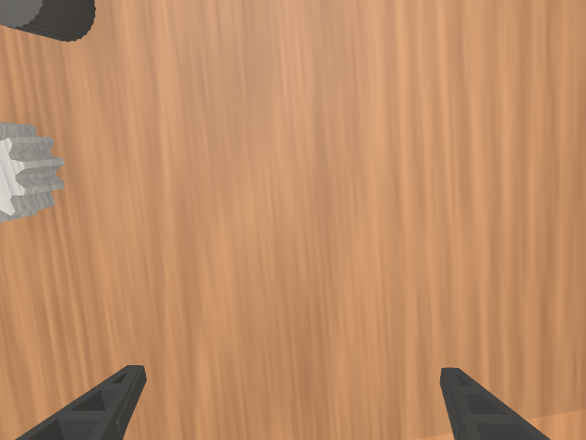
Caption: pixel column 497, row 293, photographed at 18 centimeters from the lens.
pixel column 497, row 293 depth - 18 centimeters
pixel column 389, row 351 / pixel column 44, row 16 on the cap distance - 16 centimeters
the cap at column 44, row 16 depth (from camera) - 17 centimeters
